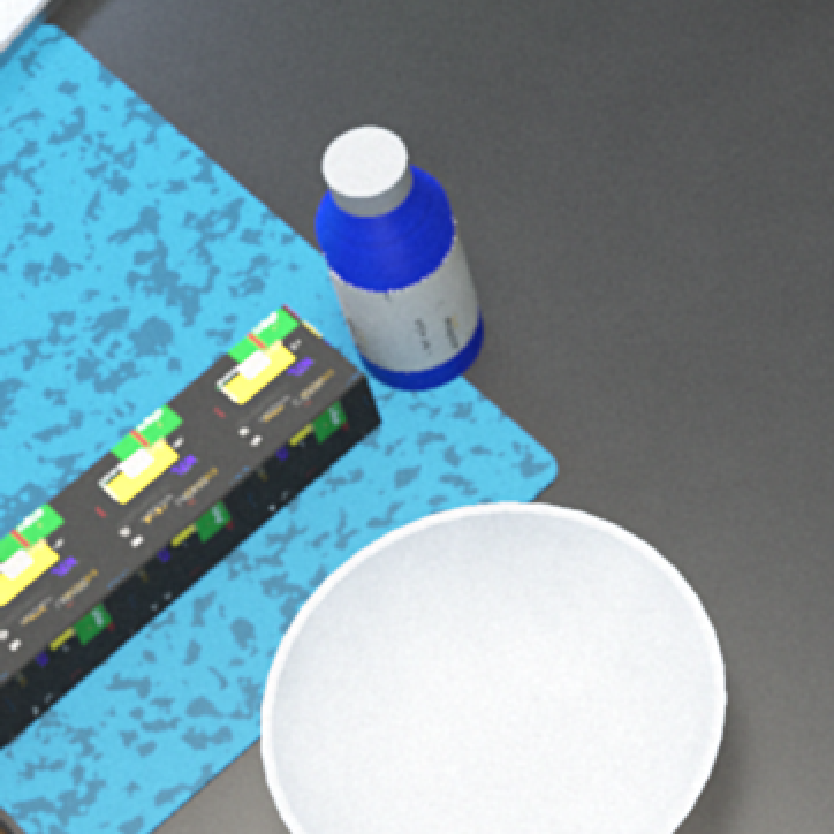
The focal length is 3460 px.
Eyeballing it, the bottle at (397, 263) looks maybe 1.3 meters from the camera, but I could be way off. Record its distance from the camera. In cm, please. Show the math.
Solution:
True size: about 4.8 cm
Edge pixels: (333, 277), (459, 240)
Size in the image = sqrt((459 - 333)^2 + (277 - 240)^2) = 131 px
Distance from the camera = focal length * true size / size in the image = 3460 * 4.8 / 131 = 126.8 cm
